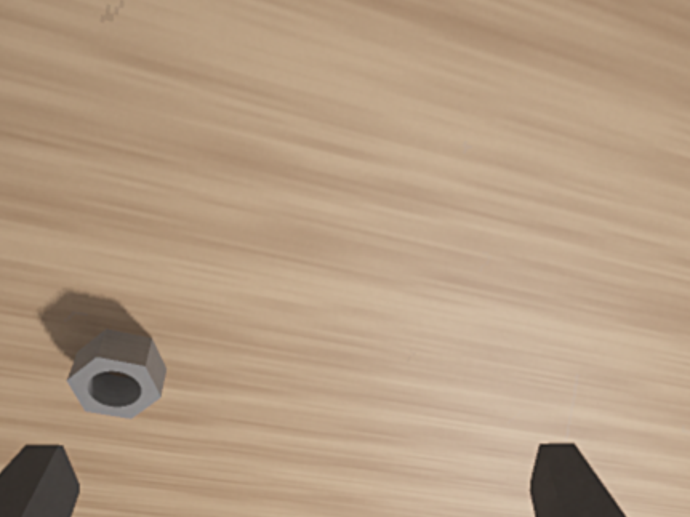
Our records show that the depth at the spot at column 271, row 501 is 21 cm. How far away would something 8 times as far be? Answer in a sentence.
That would be 168 cm.
